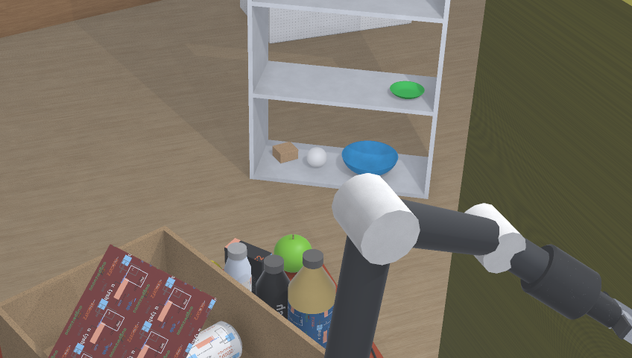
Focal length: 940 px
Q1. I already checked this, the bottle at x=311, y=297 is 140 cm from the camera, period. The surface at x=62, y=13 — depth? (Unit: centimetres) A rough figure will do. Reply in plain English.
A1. 417 cm.

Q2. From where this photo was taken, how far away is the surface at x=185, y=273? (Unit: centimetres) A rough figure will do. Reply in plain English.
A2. That's 157 cm.

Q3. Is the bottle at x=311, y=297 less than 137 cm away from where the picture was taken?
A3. No.

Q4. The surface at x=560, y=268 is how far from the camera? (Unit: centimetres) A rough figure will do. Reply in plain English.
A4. 114 cm from the camera.

